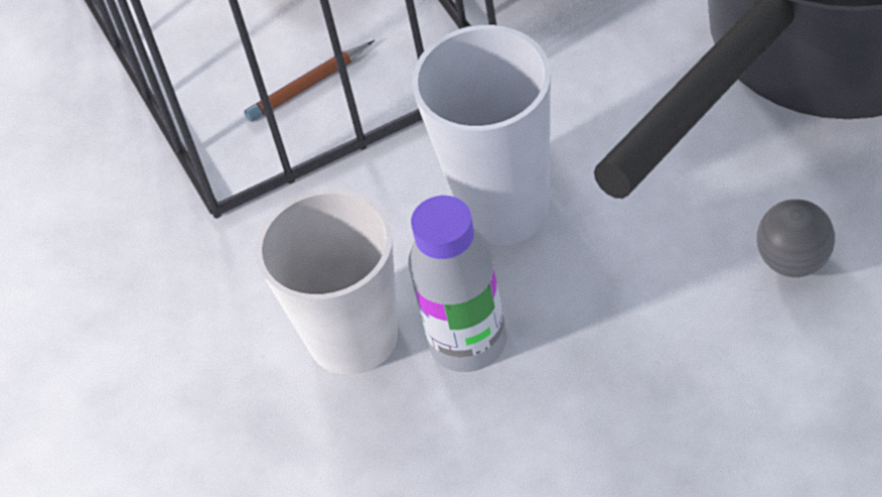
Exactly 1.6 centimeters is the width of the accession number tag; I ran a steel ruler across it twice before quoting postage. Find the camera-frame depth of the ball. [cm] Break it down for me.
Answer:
True size ≈ 4.2 cm
Edges: (757, 237), (835, 237)
Size in the image = 835 - 757 = 78 px
Focal length ≈ 1930 px
Depth = focal length · true size / size in the image = 1930 · 4.2 / 78 = 103.9 cm
